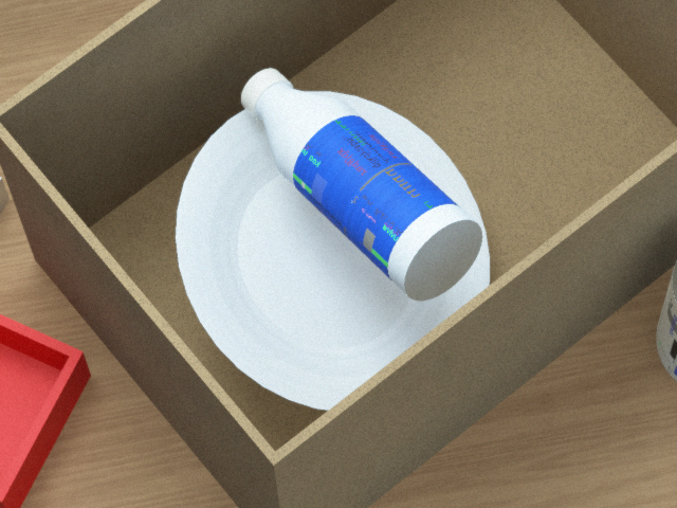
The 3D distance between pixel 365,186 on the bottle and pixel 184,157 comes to 0.22m.
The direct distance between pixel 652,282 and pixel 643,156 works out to 0.09m.
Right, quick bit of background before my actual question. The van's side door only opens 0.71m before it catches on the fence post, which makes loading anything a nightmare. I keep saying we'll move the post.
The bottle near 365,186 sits 1.46m from the camera.
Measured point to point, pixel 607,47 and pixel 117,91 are 0.34m apart.
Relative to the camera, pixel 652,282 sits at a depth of 1.61m.
